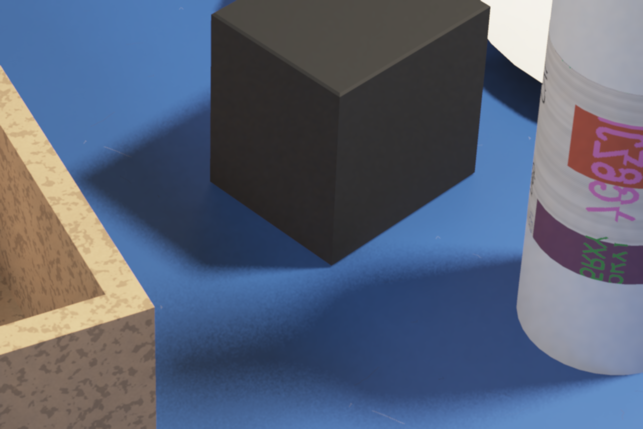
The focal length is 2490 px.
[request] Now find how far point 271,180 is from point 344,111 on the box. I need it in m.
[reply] 0.055 m
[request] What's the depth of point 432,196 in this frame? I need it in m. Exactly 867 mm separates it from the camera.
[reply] 0.867 m
